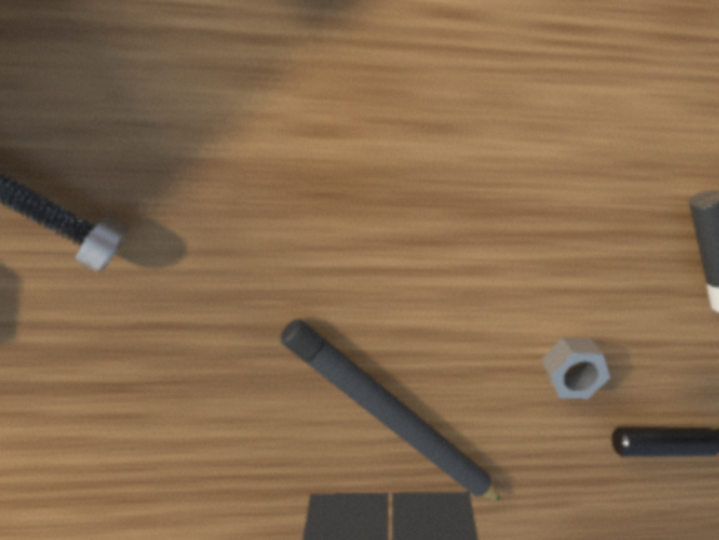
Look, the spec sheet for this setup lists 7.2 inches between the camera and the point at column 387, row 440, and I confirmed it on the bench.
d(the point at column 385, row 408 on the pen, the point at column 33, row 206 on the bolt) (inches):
4.1
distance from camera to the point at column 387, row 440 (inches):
7.2
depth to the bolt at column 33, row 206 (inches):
5.3
